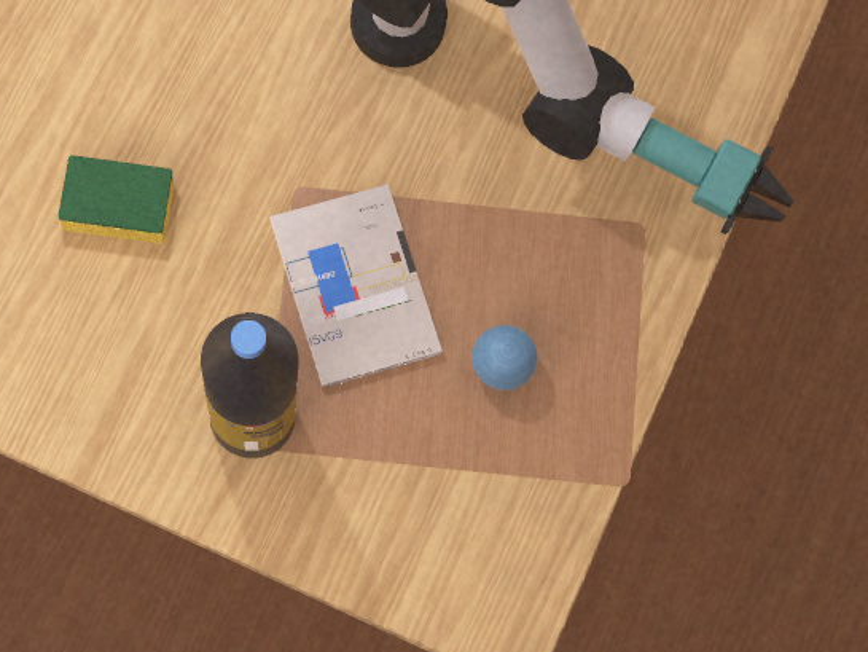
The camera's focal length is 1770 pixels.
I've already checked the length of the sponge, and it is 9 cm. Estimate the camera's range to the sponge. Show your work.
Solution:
Actual size ≈ 9.0 cm (your figure)
Opposite edges: (63, 192), (170, 206)
Size in pixels = √((170 - 63)² + (206 - 192)²) = 108 px
Distance = focal length × actual size / size in pixels = 1770 × 9.0 / 108 = 147.5 cm
